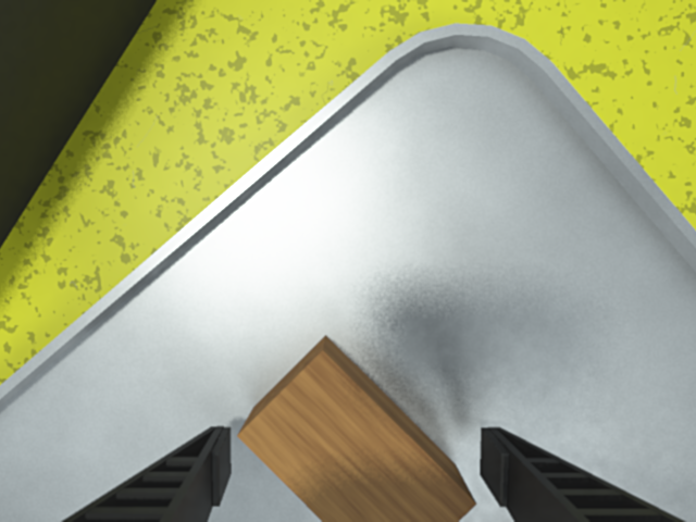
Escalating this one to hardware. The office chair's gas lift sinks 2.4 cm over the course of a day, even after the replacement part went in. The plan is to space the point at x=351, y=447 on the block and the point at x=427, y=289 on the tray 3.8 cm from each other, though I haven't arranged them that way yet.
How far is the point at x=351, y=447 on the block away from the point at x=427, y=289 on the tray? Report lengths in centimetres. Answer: about 5.2 centimeters
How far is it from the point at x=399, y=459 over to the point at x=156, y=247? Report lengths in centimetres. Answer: about 9.7 centimeters
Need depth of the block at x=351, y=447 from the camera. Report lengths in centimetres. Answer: about 12.4 centimeters
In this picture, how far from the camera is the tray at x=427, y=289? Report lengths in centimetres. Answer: about 14.7 centimeters
